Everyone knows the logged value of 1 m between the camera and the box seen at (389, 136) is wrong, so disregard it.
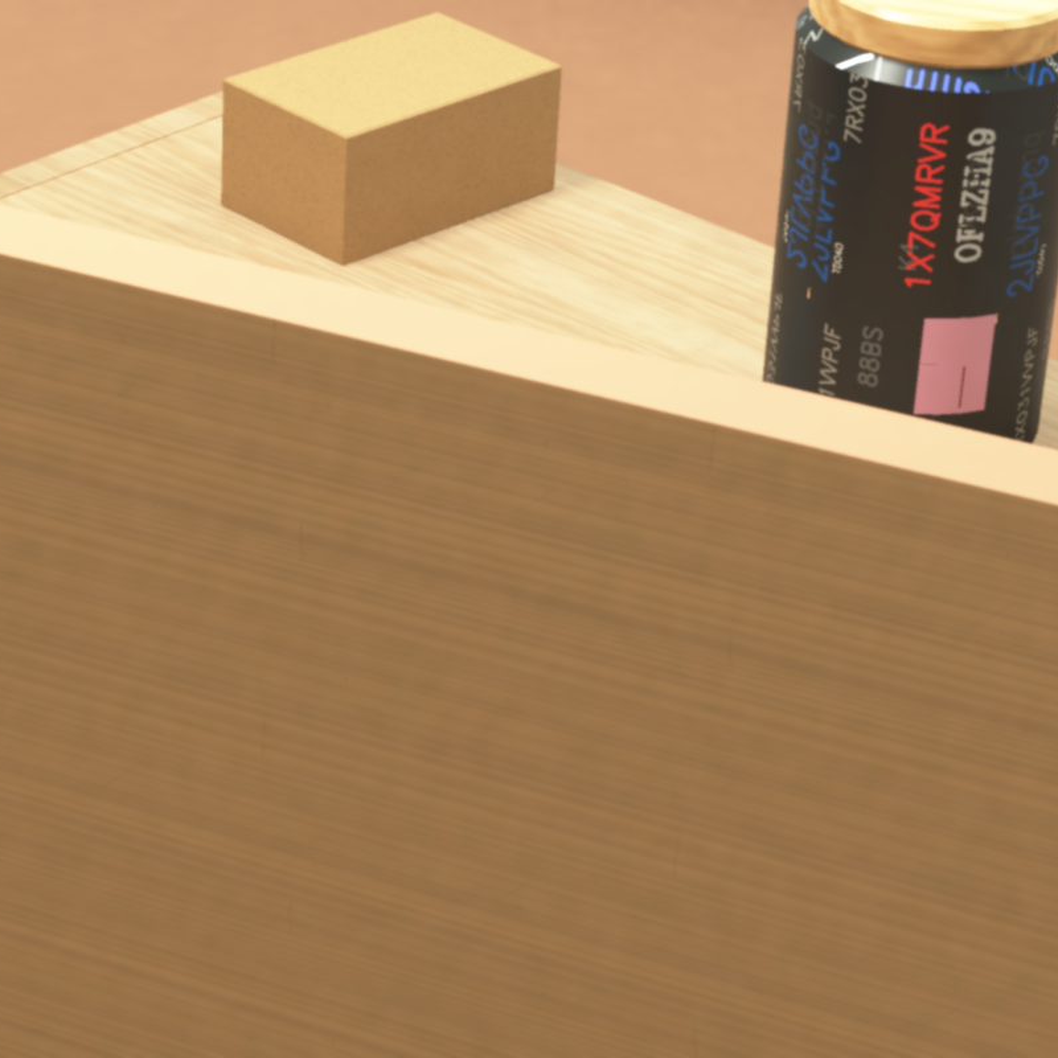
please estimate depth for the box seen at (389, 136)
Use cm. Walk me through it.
Real span ≈ 12.5 cm
Edge pixels: (221, 191), (559, 85)
Span in pixels = sqrt((559 - 221)^2 + (191 - 85)^2) = 354 px
Focal length ≈ 3870 px
Depth = focal length * real span / span in pixels = 3870 * 12.5 / 354 = 136.7 cm
